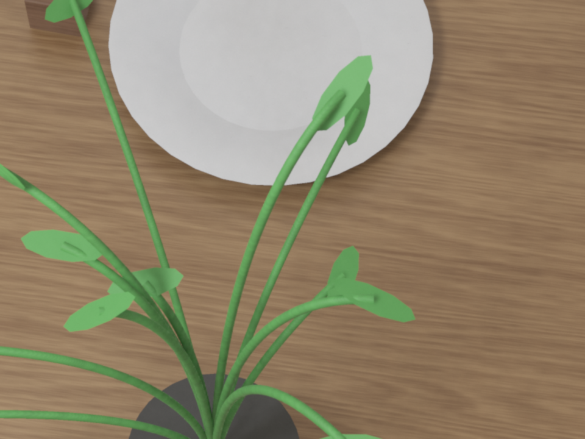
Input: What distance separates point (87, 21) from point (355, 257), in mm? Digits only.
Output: 338
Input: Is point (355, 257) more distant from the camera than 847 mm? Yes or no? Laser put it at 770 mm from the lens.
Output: No.
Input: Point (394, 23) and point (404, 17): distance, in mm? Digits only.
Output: 7
